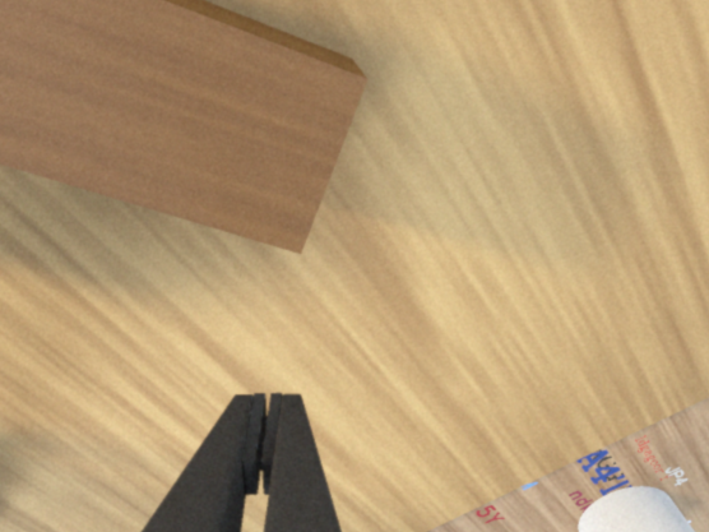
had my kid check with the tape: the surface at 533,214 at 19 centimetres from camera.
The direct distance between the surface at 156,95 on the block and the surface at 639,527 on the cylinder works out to 29 centimetres.
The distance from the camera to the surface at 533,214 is 19 centimetres.
